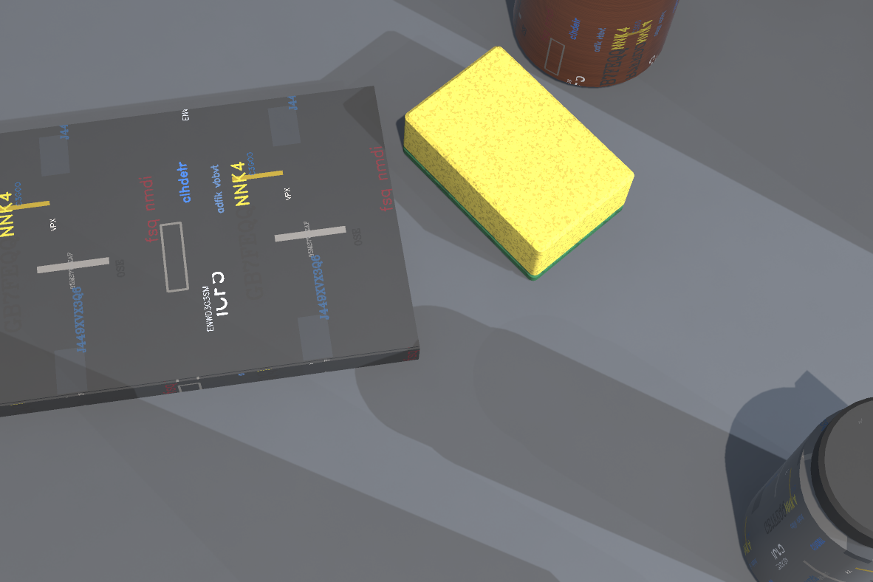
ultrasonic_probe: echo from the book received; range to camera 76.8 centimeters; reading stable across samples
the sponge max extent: 10.8 centimeters
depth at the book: 76.8 centimeters
